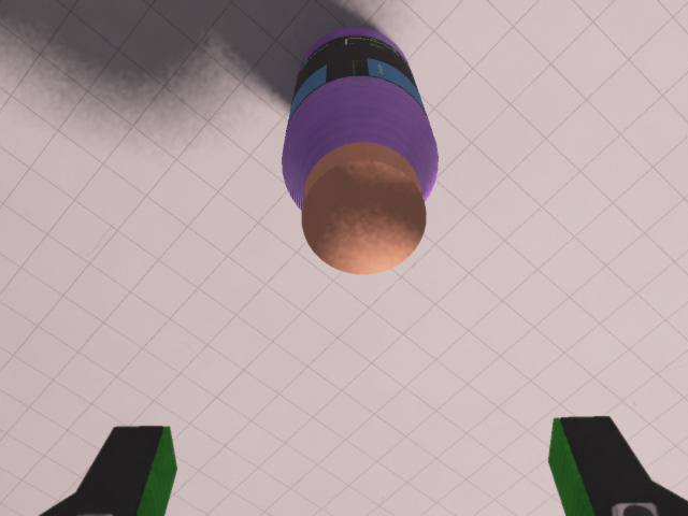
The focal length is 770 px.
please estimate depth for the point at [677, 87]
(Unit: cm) 29.5 centimeters
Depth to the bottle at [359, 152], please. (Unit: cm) 18.2 centimeters
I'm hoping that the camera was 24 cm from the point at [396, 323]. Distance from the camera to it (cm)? 34.3 centimeters
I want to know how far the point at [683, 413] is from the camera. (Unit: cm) 36.7 centimeters
